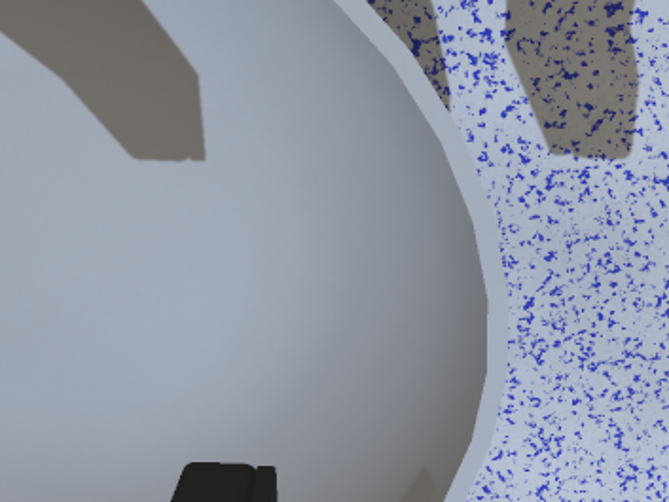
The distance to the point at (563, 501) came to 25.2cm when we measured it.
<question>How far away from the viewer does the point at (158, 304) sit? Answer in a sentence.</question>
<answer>The camera is 23.3cm from the point at (158, 304).</answer>
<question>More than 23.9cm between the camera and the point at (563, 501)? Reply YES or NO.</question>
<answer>YES</answer>
